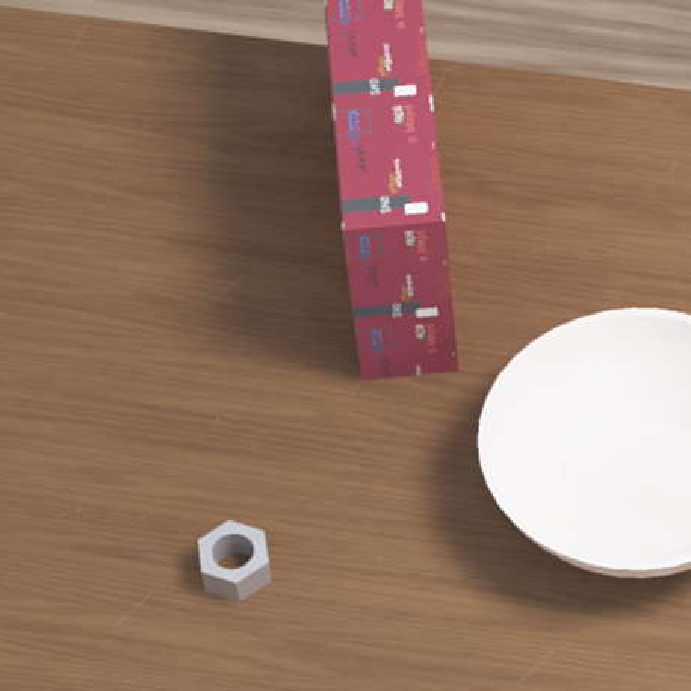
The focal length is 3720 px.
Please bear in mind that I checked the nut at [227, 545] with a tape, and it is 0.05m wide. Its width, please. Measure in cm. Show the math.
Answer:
True span ≈ 5.0 cm, as given
So the width is 5.0 cm.
